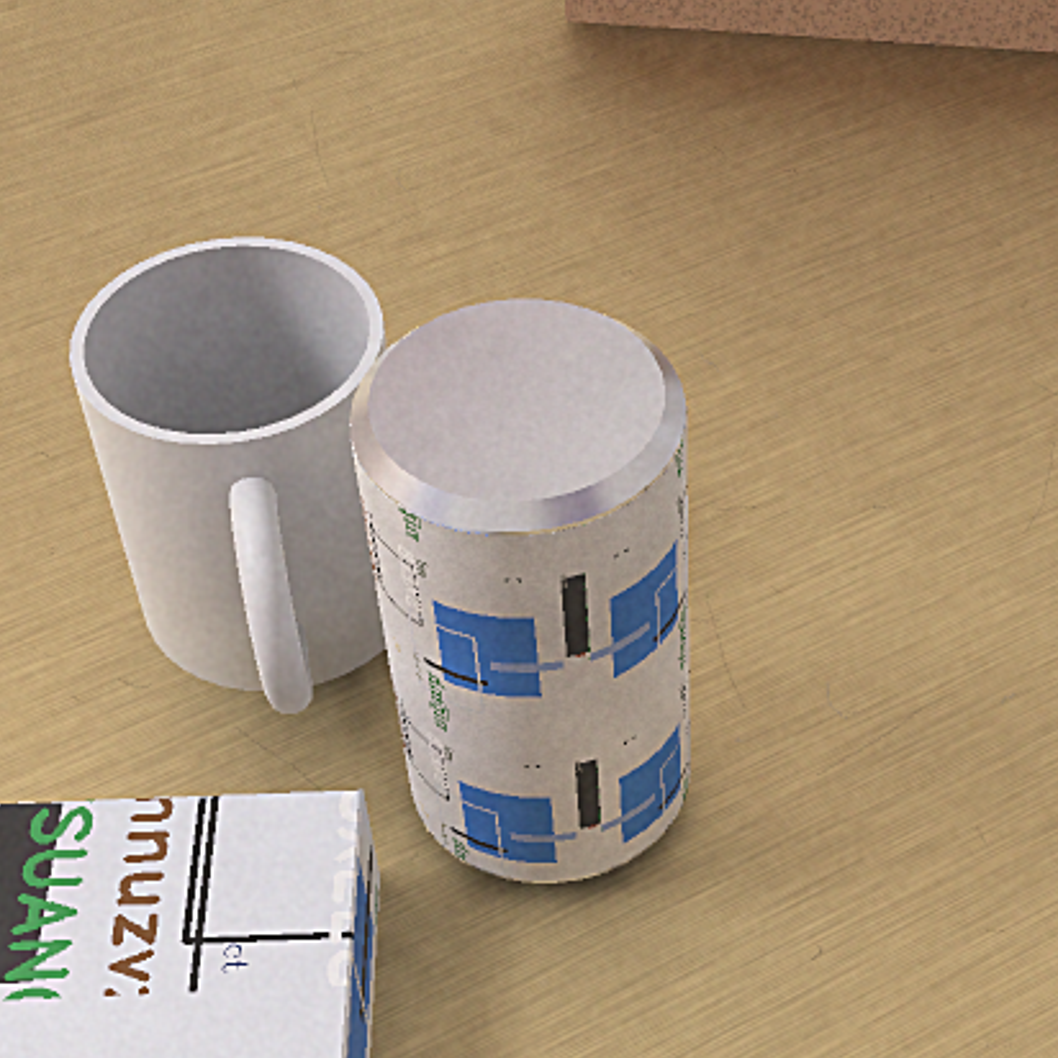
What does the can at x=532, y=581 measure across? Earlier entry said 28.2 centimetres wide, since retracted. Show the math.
Depth ≈ 45.2 cm
Edges: (378, 600), (685, 581)
Size in the image = √((685 - 378)² + (600 - 581)²) = 308 px
Focal length ≈ 2220 px
Real size = depth · size in the image / focal length = 45.2 · 308 / 2220 = 6.3 cm
